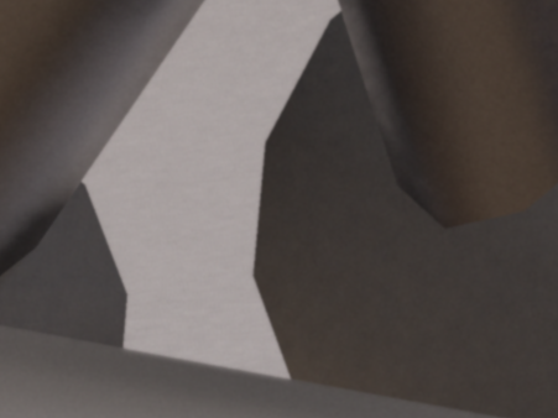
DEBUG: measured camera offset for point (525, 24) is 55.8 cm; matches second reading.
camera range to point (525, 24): 55.8 cm.
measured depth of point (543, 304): 56.1 cm.
